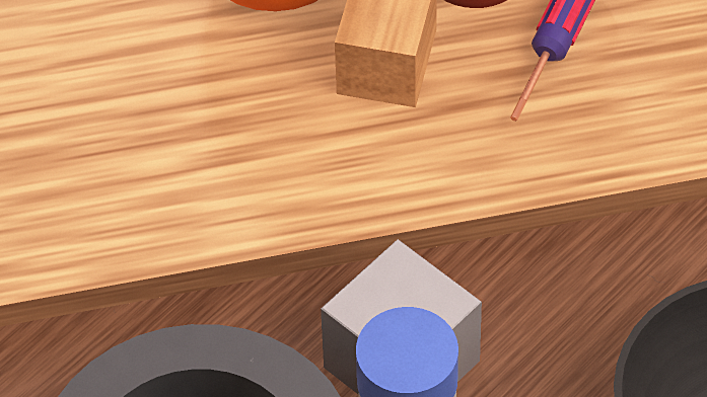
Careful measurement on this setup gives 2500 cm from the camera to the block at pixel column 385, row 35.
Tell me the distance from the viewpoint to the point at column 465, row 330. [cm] About 109.1 cm.
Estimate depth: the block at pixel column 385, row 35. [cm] Roughly 115.4 cm. The 2500 cm figure must have the wrong number or unit.
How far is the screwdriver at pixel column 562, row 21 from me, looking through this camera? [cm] About 118.1 cm.
